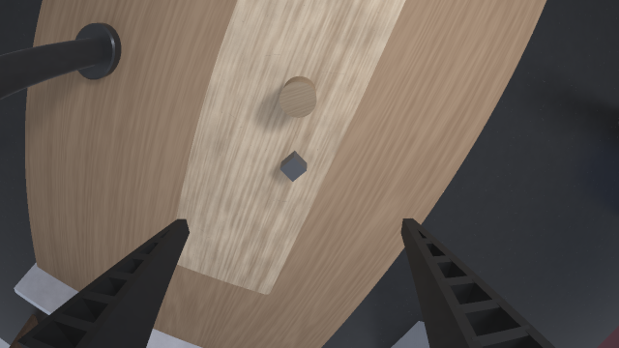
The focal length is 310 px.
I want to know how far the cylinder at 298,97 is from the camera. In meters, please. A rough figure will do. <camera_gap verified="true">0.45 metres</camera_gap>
0.45
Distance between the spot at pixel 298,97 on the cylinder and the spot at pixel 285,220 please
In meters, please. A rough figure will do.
0.27
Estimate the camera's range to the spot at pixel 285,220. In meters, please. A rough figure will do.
0.62
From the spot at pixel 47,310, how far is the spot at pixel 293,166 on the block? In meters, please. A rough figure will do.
0.86
